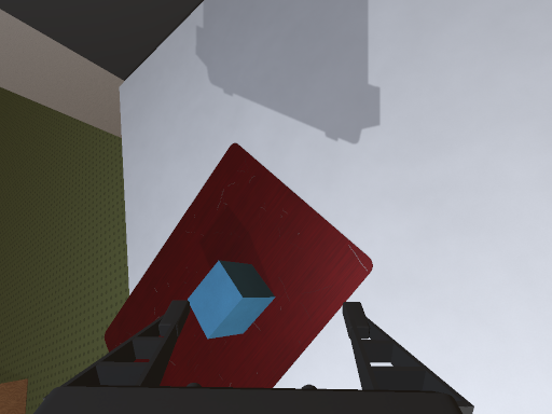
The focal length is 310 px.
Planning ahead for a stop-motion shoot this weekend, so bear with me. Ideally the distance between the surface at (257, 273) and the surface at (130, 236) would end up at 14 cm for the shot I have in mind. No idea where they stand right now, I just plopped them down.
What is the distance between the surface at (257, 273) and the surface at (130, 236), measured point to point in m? 0.247
